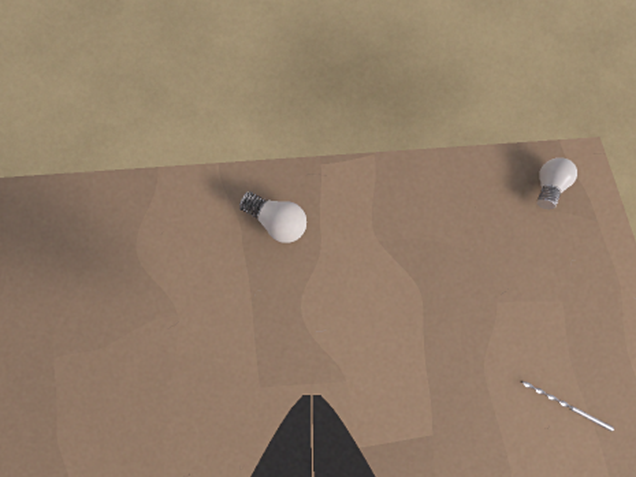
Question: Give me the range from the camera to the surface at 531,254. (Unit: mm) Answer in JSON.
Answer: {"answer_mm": 274}

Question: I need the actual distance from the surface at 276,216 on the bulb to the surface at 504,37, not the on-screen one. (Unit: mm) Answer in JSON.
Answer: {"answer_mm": 241}

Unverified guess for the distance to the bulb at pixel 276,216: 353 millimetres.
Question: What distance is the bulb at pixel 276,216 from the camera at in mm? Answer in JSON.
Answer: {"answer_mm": 241}

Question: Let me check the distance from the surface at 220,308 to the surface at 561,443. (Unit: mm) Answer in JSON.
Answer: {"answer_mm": 217}

